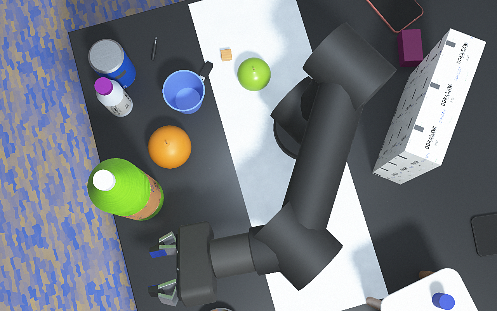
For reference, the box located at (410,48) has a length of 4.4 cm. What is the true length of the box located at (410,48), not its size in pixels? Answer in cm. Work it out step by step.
Physical size ≈ 4.4 cm (given)
No estimate is needed, so the answer is 4.4 cm.
